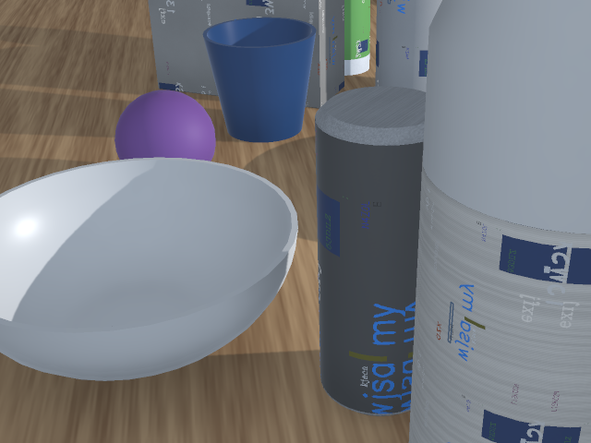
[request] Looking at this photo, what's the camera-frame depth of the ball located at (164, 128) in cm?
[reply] 50.9 centimeters
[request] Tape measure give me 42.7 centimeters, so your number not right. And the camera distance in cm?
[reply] 42.7 centimeters
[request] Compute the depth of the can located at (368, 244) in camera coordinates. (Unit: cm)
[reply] 25.4 centimeters
